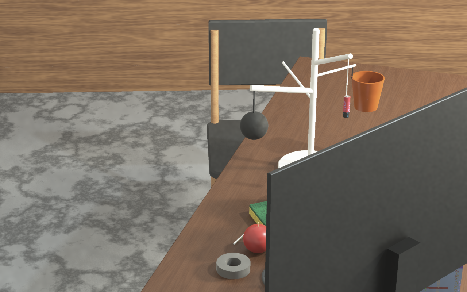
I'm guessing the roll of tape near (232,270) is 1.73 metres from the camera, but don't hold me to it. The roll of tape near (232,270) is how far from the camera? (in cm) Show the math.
True span ≈ 6.9 cm
Edges: (216, 265), (250, 265)
Apparent span = 250 - 216 = 34 px
Focal length ≈ 1020 px
Distance = focal length · true span / apparent span = 1020 · 6.9 / 34 = 207.0 cm
